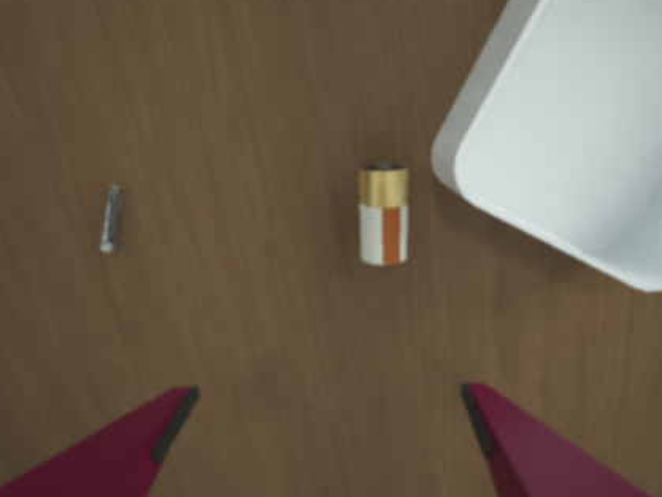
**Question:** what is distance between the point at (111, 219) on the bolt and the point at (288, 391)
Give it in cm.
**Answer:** 15.3 cm

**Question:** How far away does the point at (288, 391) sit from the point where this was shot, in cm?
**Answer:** 25.7 cm

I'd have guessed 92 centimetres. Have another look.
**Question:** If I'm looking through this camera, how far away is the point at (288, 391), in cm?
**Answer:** 25.7 cm

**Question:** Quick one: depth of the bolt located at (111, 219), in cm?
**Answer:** 21.9 cm

